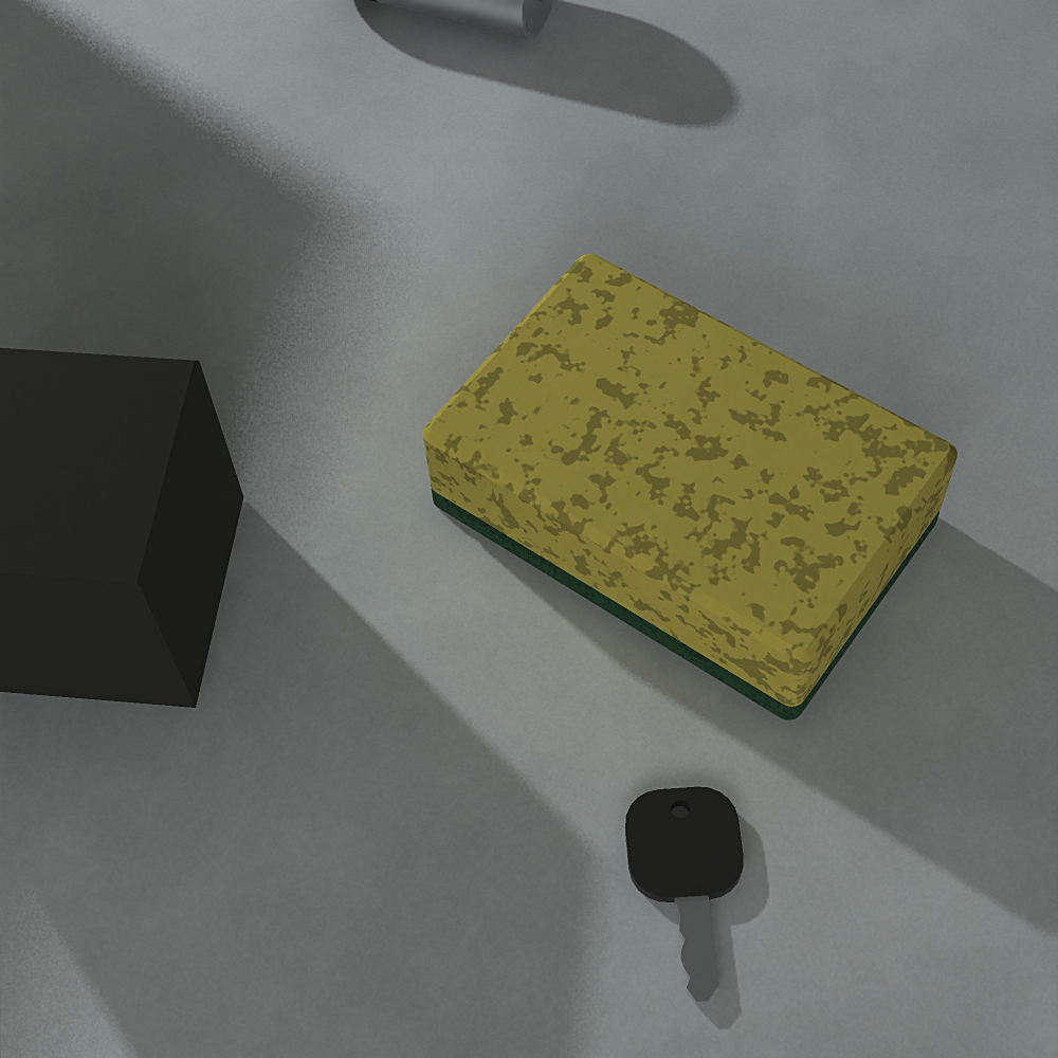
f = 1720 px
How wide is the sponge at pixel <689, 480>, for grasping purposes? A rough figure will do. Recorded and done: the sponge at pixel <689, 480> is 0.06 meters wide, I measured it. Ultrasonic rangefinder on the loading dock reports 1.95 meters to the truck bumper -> 0.06 meters
